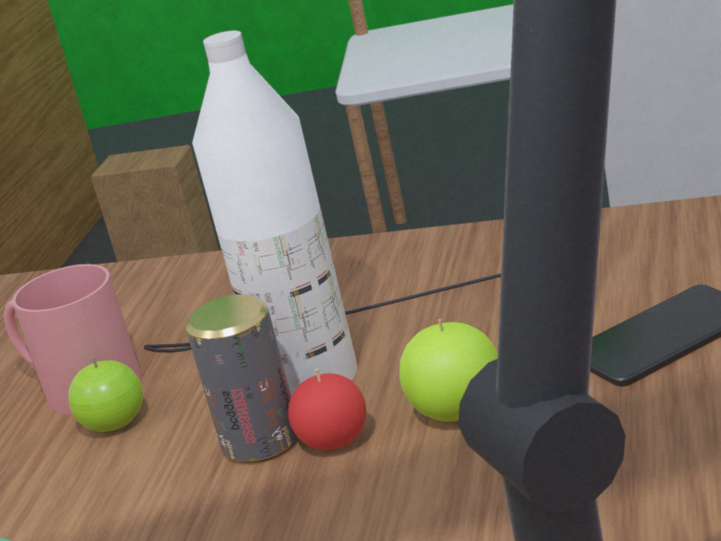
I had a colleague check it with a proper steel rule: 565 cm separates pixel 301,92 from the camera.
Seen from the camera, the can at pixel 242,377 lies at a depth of 140 cm.
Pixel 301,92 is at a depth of 565 cm.
